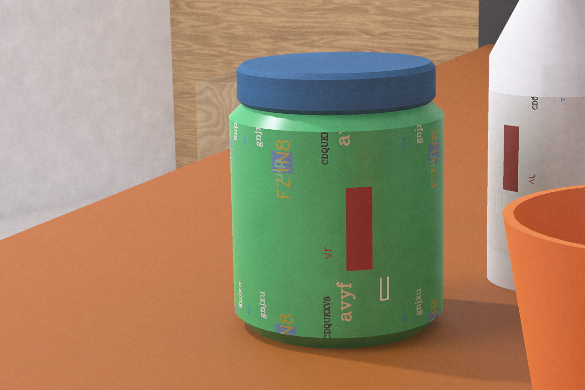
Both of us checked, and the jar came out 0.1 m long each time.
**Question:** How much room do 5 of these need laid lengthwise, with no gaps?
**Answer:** 0.5 m

